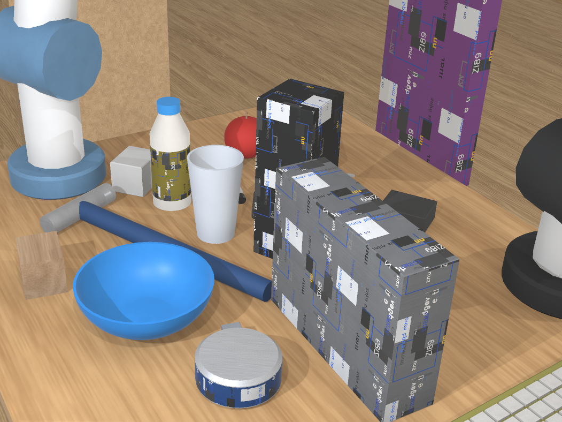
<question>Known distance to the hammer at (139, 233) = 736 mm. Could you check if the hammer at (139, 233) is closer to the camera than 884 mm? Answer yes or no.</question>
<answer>yes</answer>
